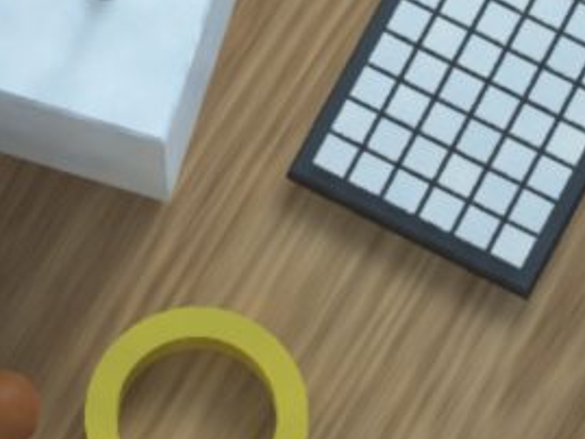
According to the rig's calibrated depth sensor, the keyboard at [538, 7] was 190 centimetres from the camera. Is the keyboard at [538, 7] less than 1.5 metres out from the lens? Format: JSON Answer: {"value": false}
